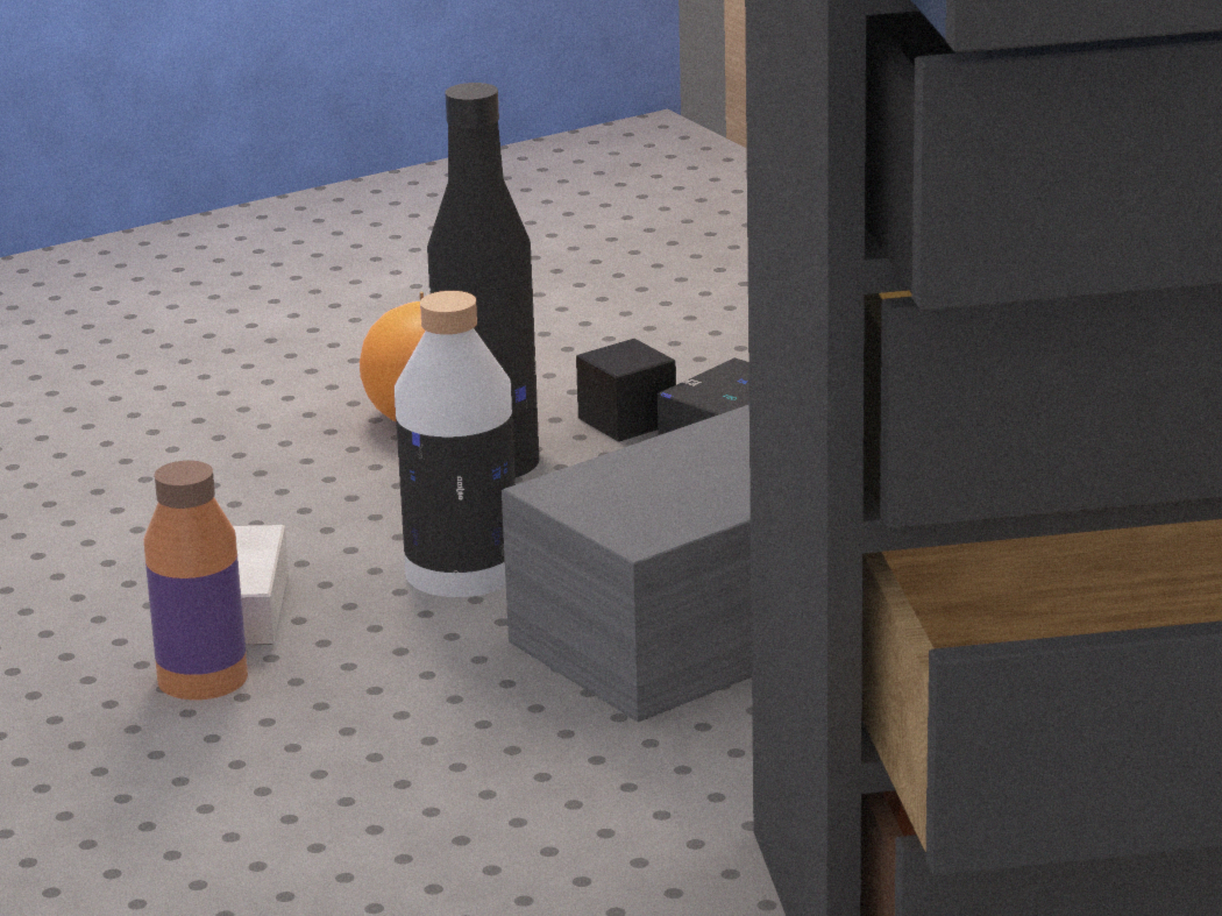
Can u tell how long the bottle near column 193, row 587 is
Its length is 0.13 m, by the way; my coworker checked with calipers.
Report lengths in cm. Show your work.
Actual size ≈ 13.0 cm (from the question)
So the length is 13.0 cm.
